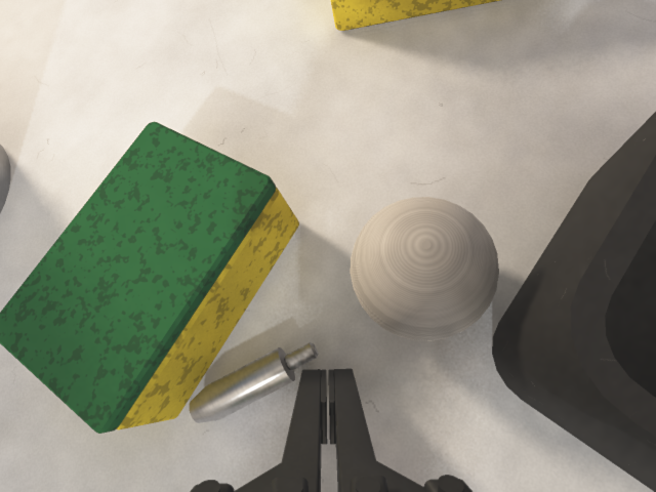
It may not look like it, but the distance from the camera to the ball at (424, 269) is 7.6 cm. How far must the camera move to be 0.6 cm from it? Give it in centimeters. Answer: 7 cm
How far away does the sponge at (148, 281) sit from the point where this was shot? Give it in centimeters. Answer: 9.2 cm
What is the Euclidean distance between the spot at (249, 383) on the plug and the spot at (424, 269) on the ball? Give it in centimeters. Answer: 5.7 cm
